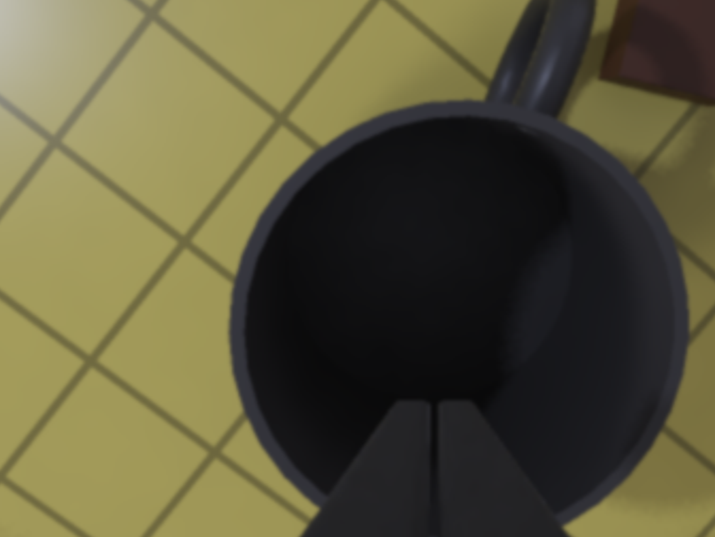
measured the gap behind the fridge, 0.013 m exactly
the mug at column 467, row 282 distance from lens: 0.294 m
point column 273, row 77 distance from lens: 0.29 m
